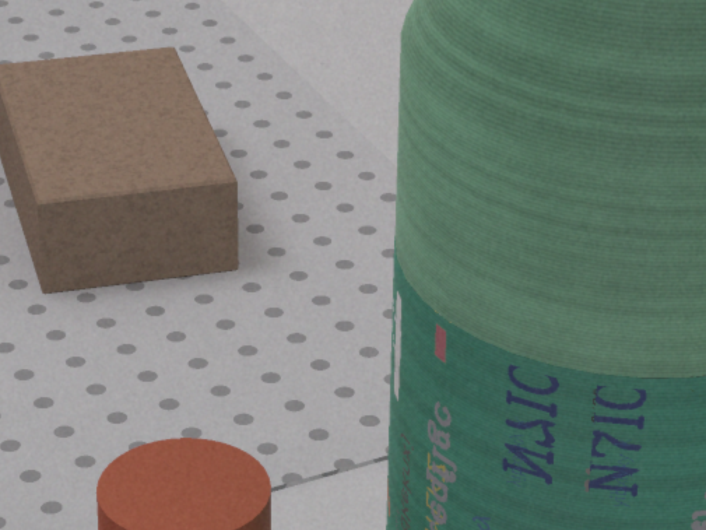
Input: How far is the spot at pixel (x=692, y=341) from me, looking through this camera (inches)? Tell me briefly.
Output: 14.5 inches, roughly.
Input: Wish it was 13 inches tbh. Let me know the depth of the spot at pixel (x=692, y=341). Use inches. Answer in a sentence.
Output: It's 14.5 inches away.
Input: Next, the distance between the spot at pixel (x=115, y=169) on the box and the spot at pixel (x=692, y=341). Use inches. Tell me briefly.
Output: About 12.8 inches.
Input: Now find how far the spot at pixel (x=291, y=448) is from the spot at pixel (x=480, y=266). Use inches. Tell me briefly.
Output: Roughly 9.6 inches.
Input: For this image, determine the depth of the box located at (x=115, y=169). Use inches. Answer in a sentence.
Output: The depth is 26.4 inches.
